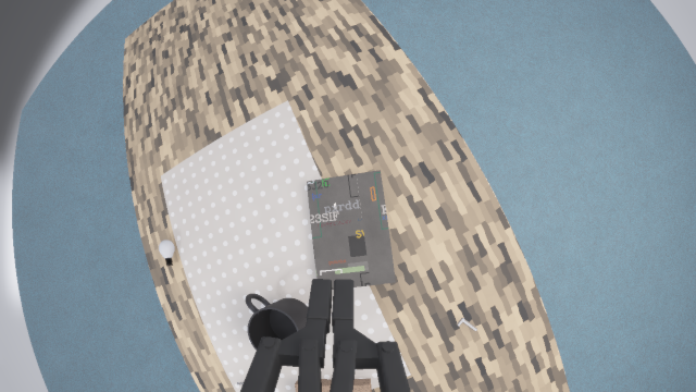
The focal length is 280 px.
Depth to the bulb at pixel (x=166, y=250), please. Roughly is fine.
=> 0.51m
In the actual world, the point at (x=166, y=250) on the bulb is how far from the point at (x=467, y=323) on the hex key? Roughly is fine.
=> 0.61m
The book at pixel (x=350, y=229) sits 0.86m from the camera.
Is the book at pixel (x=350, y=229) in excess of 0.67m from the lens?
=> yes
